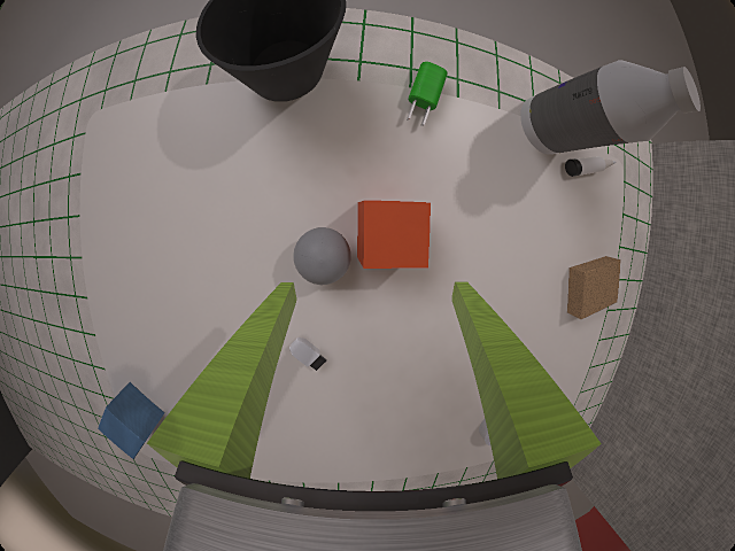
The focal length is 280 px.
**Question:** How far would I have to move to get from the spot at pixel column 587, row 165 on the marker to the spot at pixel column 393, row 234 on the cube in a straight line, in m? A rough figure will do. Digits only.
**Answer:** 0.23

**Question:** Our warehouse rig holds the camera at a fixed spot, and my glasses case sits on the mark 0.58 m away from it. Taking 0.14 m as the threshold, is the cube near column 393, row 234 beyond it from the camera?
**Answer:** Yes.

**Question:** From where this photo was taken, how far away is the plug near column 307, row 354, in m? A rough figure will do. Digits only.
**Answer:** 0.23

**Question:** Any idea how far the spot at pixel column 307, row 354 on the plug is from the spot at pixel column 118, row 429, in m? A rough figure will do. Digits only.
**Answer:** 0.23

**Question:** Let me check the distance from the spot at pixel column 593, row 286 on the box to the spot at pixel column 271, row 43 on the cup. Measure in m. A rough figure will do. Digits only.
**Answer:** 0.4

